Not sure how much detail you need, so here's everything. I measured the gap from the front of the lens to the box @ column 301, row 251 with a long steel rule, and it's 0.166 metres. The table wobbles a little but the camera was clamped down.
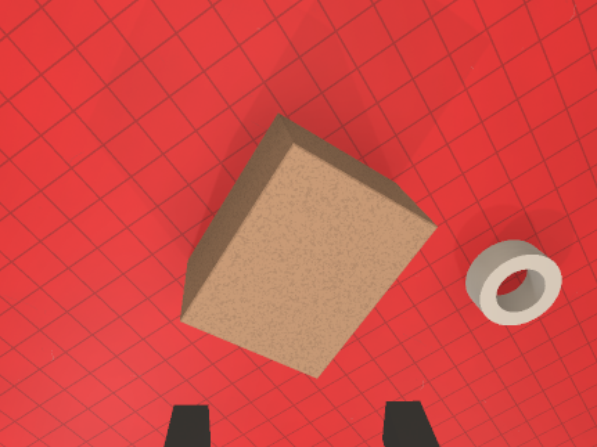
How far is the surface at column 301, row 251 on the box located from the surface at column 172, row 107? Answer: It comes to 0.077 metres.
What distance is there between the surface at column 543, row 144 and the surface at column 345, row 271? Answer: Straight line: 0.113 metres.
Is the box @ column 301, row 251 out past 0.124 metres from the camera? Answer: Yes
